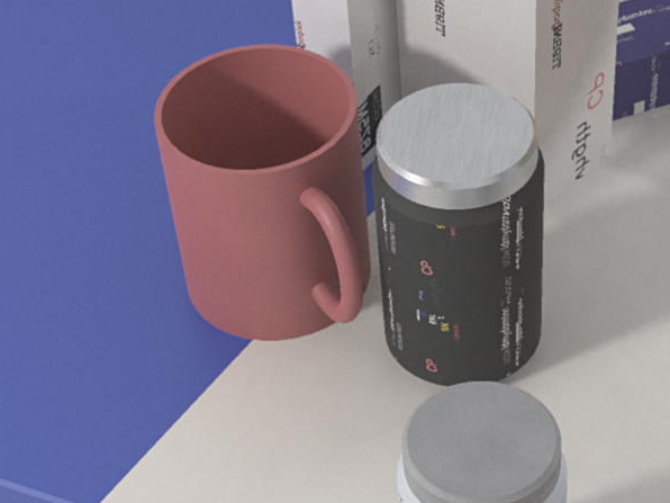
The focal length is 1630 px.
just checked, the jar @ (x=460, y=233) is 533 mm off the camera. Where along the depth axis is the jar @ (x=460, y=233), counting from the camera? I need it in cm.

53.3

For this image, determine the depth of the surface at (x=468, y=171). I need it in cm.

52.6

